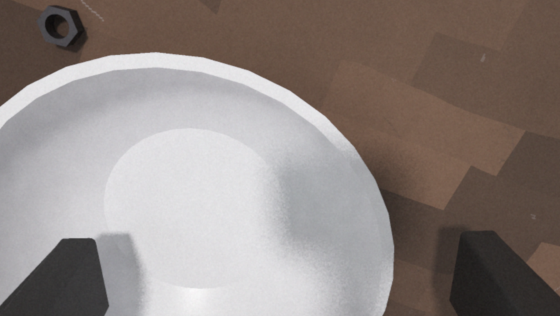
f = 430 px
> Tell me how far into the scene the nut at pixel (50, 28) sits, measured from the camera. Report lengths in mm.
120 mm
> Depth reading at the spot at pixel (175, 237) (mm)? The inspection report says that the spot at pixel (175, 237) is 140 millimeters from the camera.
140 mm
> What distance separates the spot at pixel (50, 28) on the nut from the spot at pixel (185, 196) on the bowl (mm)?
60 mm
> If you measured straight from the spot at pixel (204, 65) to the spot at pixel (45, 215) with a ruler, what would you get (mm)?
72 mm
